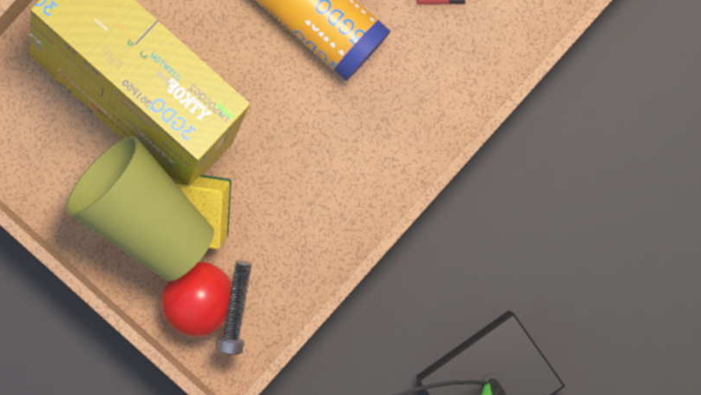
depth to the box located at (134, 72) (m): 2.1
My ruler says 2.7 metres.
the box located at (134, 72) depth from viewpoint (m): 2.7
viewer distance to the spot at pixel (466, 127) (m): 2.9
